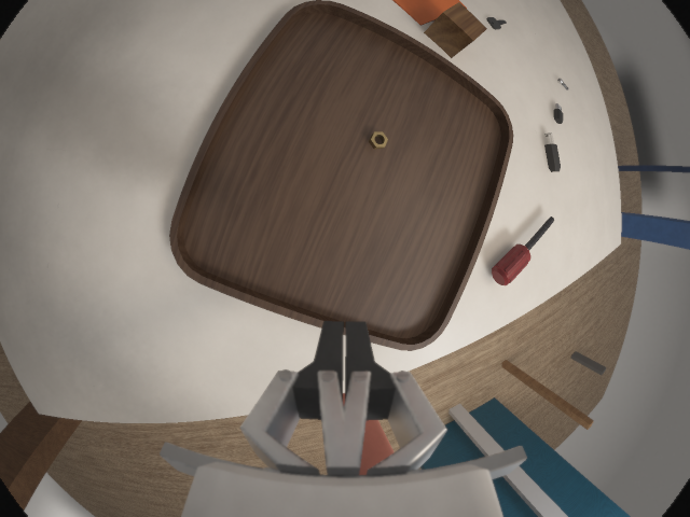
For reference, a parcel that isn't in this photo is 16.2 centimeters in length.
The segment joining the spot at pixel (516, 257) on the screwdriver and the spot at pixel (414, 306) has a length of 12.3 centimeters.
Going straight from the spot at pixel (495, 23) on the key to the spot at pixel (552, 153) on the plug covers 19.7 centimeters.
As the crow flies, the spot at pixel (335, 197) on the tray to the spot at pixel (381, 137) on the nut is 6.3 centimeters.
